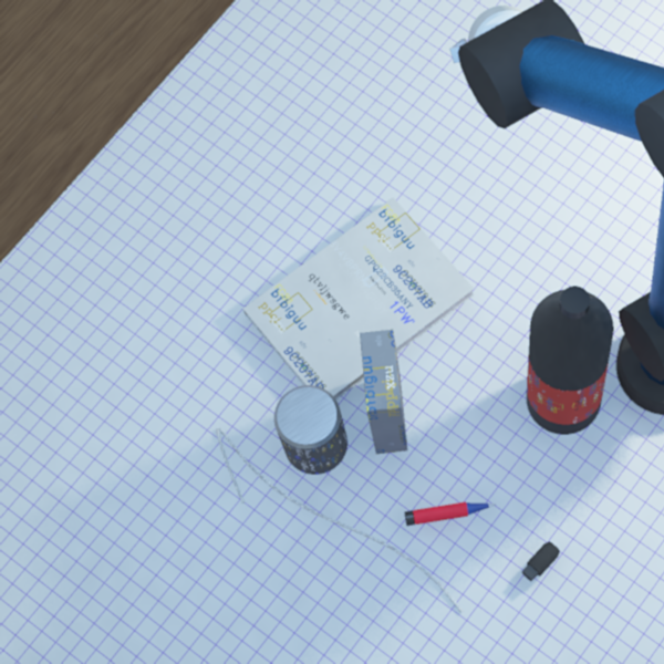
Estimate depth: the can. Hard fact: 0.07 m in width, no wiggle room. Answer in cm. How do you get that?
Physical span = 7.0 cm (as stated)
Edges: (281, 440), (342, 419)
Span in the image = √((342 - 281)² + (440 - 419)²) = 65 px
Focal length ≈ 1760 px
Distance from the camera = focal length × physical span / span in the image = 1760 × 7.0 / 65 = 189.5 cm
